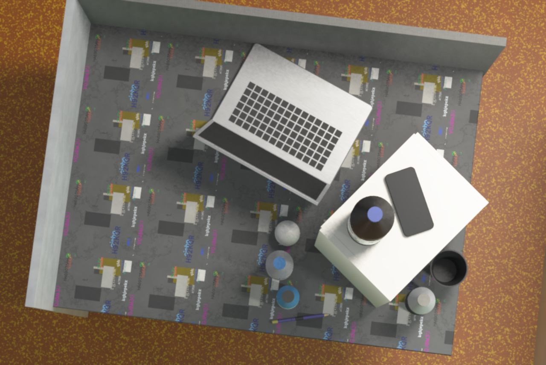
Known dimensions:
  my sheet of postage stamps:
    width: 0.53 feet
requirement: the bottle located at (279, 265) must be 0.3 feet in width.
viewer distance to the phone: 12.4 feet.
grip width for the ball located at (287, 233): 0.2 feet.
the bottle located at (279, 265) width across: 0.2 feet.
